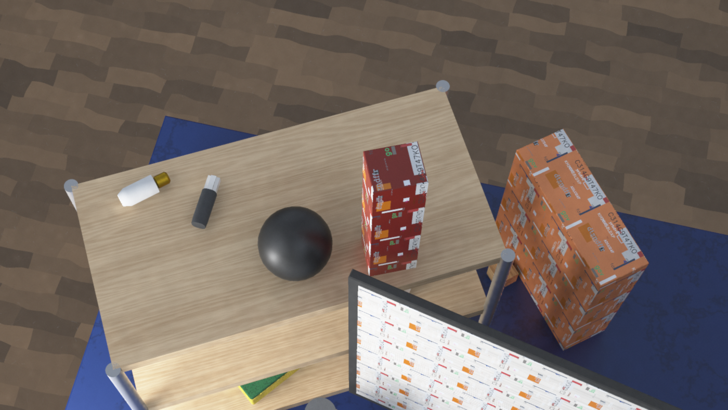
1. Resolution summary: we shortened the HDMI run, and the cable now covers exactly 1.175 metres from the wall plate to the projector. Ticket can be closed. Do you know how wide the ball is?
roughly 0.065 metres
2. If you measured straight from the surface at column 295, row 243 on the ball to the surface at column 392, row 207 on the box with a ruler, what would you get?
roughly 0.118 metres
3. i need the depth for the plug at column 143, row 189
roughly 1.061 metres
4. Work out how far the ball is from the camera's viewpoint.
roughly 0.99 metres
